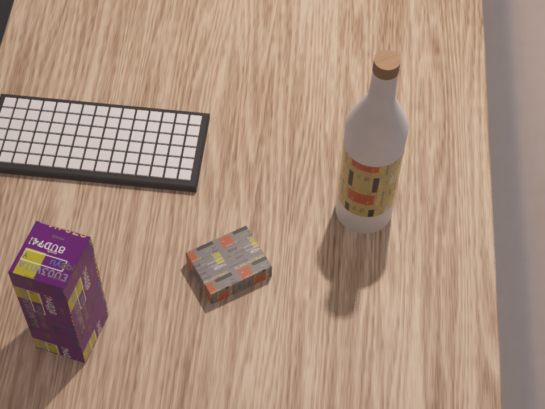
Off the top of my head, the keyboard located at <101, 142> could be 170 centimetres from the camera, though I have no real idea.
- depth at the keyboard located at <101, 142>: 147.8 centimetres
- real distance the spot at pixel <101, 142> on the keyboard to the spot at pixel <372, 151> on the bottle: 41.3 centimetres
